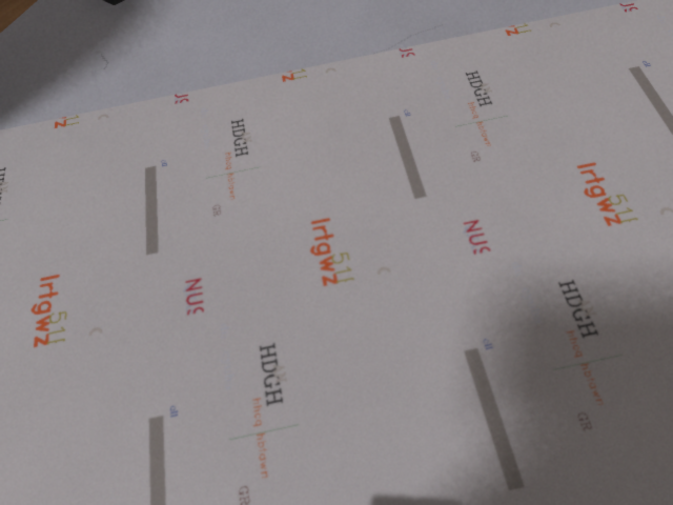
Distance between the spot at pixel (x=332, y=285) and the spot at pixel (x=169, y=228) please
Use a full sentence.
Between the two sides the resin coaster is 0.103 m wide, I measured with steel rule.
The 3D distance between the spot at pixel (x=332, y=285) and the spot at pixel (x=169, y=228) comes to 0.041 m.
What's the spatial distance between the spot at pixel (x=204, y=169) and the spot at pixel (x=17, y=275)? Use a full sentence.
Between the spot at pixel (x=204, y=169) and the spot at pixel (x=17, y=275), the distance is 0.048 m.
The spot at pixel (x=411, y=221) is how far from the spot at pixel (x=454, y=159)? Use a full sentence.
Measured point to point, the spot at pixel (x=454, y=159) and the spot at pixel (x=411, y=221) are 0.02 m apart.
